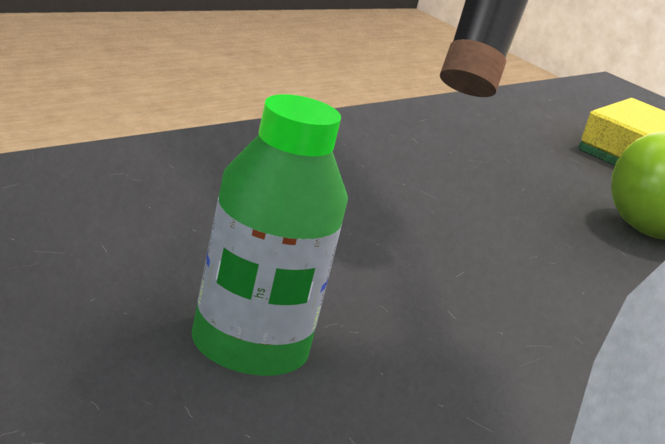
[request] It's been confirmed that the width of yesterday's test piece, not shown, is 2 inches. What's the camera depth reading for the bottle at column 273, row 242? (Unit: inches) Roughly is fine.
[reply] 17
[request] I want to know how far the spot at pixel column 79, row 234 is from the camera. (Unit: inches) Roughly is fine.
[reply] 21
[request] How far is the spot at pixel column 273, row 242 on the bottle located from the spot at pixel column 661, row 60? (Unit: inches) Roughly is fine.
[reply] 128
